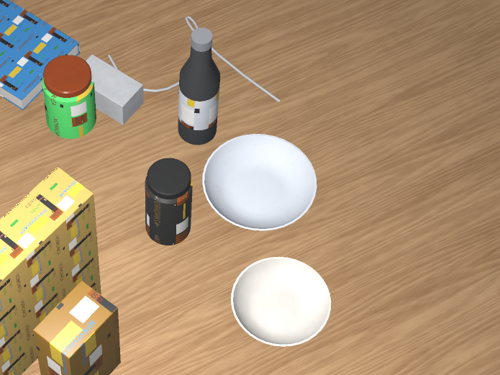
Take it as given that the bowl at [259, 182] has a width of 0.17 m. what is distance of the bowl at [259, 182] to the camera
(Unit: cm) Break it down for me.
Actual span = 17.0 cm (given)
Endpoints: (202, 182), (316, 182)
Span in the image = 316 - 202 = 114 px
Focal length ≈ 1310 px
Depth = focal length · actual span / span in the image = 1310 · 17.0 / 114 = 195.4 cm
